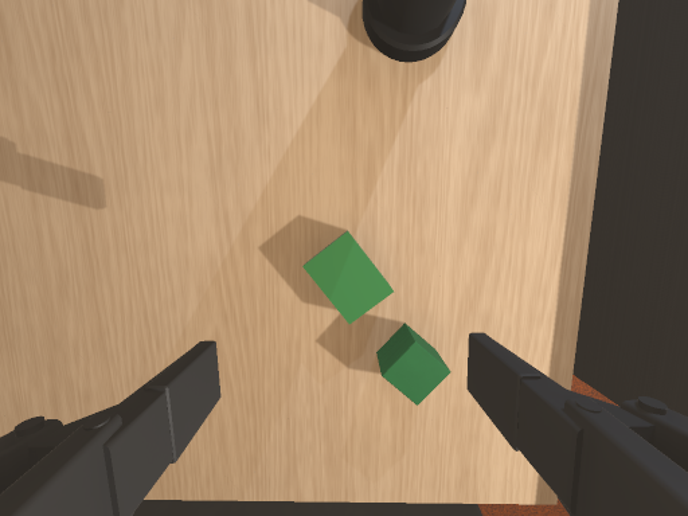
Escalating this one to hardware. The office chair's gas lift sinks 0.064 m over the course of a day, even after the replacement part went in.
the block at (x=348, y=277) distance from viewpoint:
0.248 m
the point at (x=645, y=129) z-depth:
0.455 m
